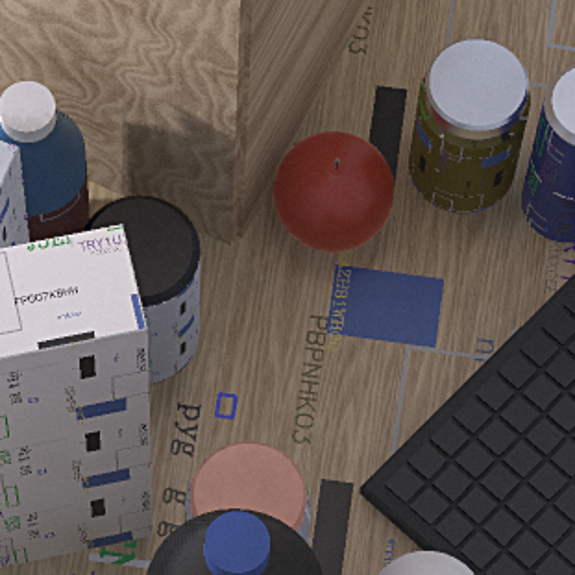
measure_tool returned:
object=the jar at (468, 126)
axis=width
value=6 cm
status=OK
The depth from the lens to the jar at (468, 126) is 171 cm.
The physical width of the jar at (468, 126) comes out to 6 cm.
